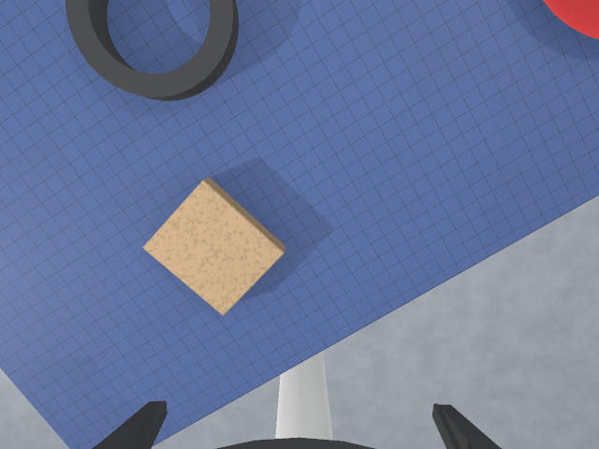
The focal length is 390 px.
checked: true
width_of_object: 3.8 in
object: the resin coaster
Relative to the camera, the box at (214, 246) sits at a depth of 11 in.
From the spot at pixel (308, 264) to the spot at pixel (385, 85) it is 5.6 in.
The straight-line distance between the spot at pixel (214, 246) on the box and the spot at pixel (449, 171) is 7.1 in.
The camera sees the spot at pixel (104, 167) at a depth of 11.3 in.
